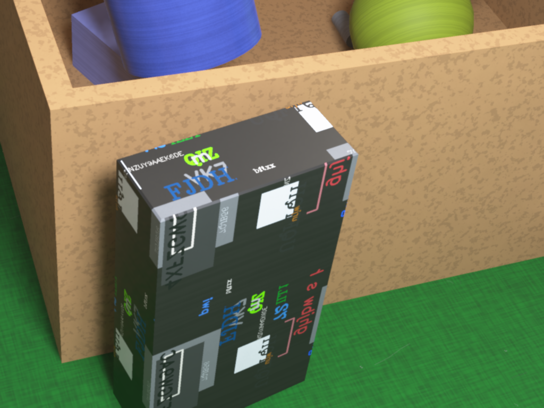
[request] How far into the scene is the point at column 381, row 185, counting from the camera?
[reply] Close to 52.2 centimeters.
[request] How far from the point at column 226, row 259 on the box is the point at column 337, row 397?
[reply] I get 14.4 centimeters.
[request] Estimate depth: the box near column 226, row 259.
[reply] Roughly 42.7 centimeters.
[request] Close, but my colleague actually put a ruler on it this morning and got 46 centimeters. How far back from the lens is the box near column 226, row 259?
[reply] Depth: 46 centimeters.
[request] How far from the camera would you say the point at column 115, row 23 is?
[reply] Depth: 64.3 centimeters.
